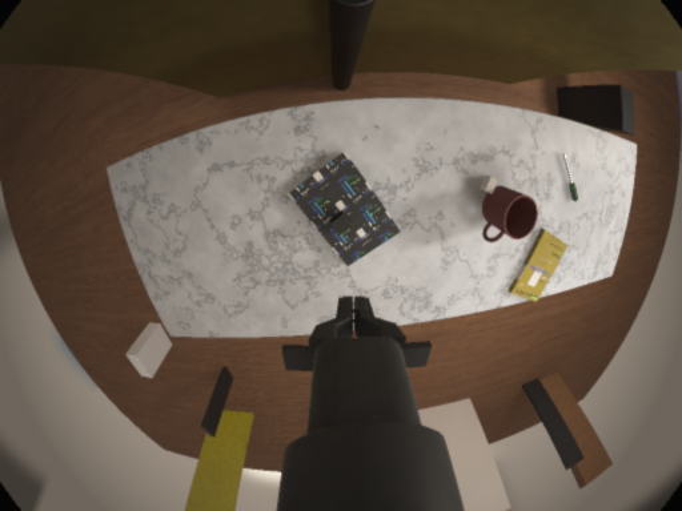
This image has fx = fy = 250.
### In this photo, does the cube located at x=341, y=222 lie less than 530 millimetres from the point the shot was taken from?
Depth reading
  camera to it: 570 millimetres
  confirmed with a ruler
No.

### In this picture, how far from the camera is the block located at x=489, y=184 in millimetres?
560 millimetres.

